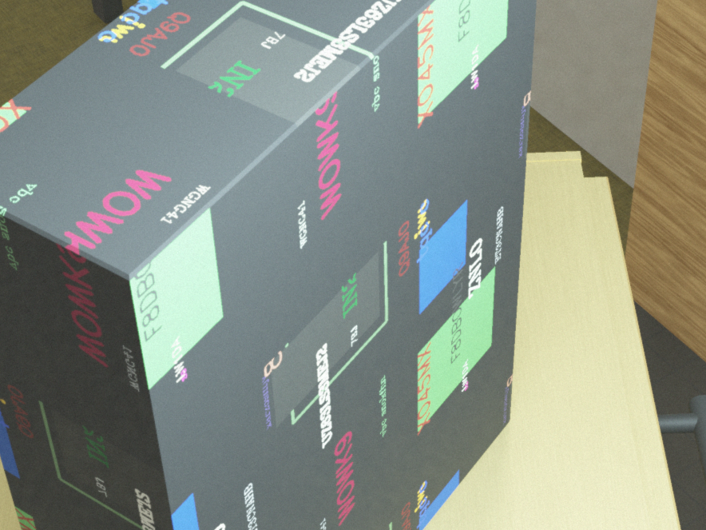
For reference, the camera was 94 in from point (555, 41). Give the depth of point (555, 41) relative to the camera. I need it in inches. 94 in
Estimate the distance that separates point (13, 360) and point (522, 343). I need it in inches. about 9.6 in
